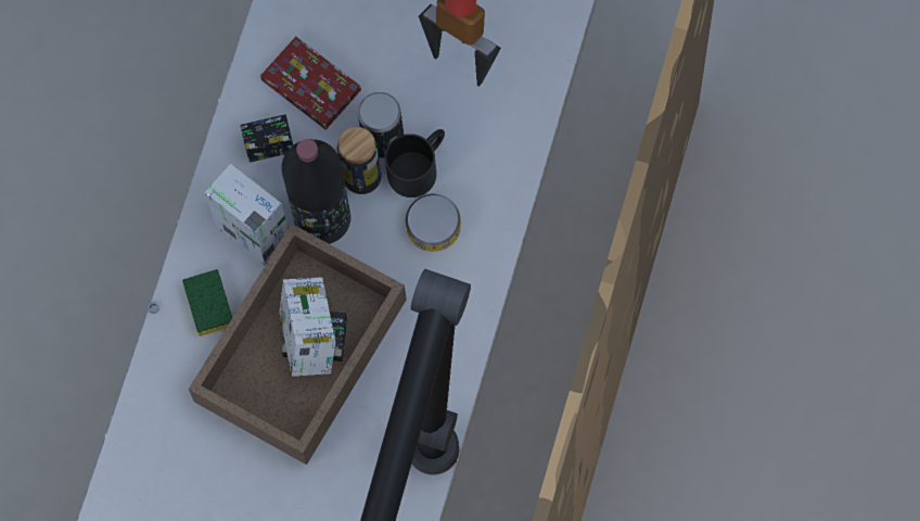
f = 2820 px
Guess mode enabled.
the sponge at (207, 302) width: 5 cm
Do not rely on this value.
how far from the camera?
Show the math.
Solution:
Actual span ≈ 5.6 cm
Endpoints: (191, 307), (226, 297)
Apparent span = √((226 − 191)² + (307 − 297)²) = 36 px
Distance from the camera = focal length × actual span ÷ apparent span = 2820 × 5.6 ÷ 36 = 438.7 cm
